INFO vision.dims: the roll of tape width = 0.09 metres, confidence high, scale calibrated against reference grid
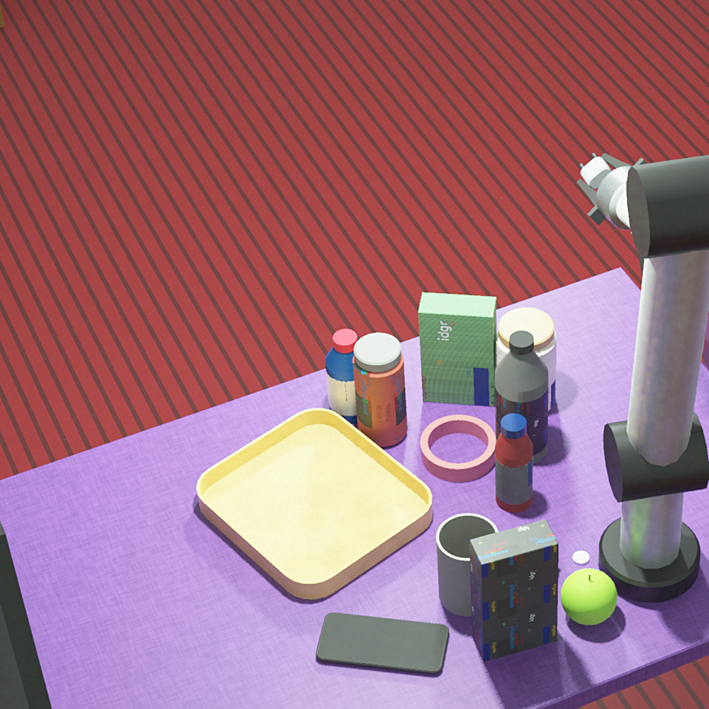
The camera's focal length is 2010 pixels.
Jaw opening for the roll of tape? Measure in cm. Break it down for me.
Actual size = 9.0 cm (your figure)
There's nothing to calculate: the width is 9.0 cm.
